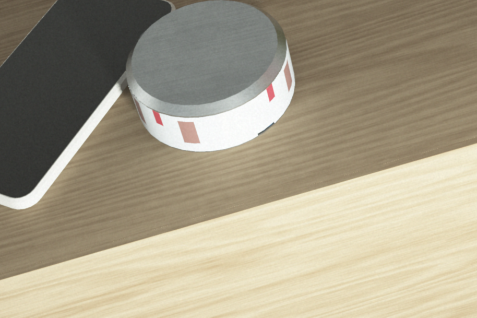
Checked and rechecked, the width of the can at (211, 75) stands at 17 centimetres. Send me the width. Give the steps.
Real size: about 17.0 cm (given)
There's nothing to calculate: the width is 17.0 cm.
